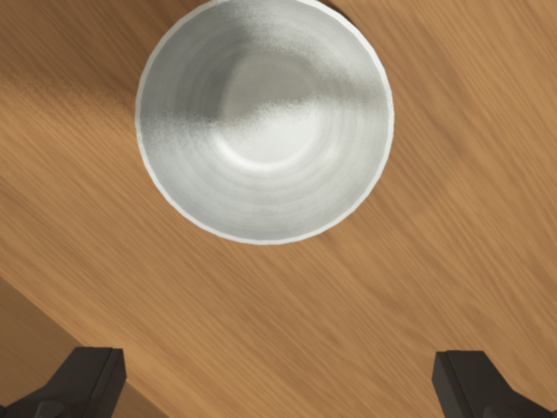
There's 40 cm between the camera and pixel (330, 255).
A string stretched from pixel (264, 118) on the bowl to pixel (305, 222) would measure 7.5 cm.
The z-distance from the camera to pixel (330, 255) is 40 cm.
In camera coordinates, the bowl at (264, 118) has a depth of 35.5 cm.
